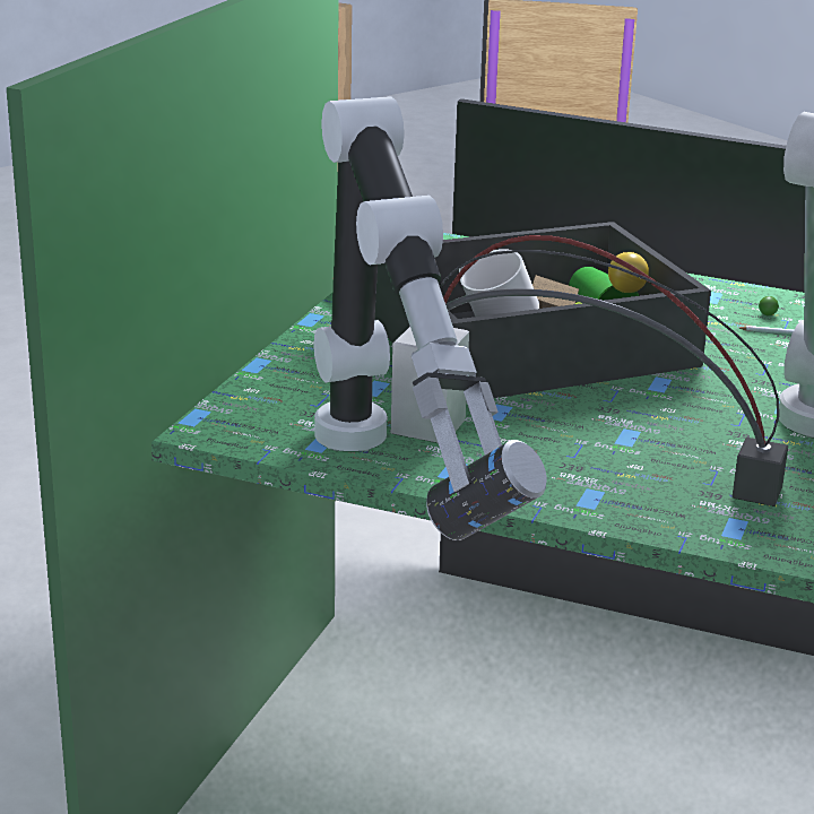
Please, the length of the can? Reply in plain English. Around 0.13 m, longest side.
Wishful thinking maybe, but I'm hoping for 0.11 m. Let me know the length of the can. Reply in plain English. It comes to about 0.13 m.
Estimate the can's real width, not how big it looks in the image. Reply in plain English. That'd be about 0.06 m.
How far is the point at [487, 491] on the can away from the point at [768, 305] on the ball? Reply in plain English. Looks like 0.99 m.
